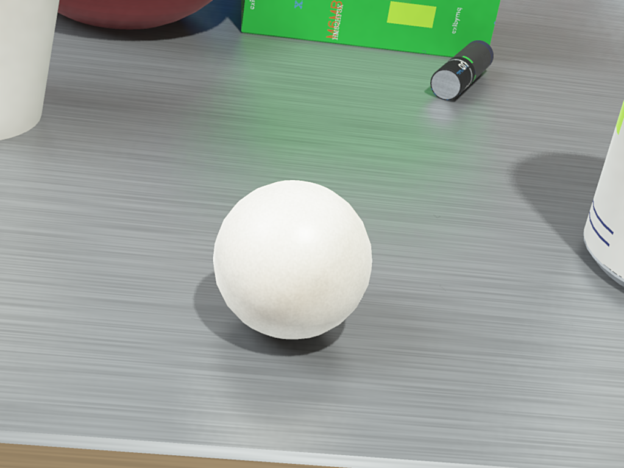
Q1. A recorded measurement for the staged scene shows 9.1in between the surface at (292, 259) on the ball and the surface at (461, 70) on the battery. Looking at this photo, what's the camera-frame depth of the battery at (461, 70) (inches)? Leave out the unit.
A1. 19.1

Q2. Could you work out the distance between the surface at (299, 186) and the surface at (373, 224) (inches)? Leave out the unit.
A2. 3.4

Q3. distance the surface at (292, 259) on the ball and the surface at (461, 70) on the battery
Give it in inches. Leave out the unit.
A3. 9.1

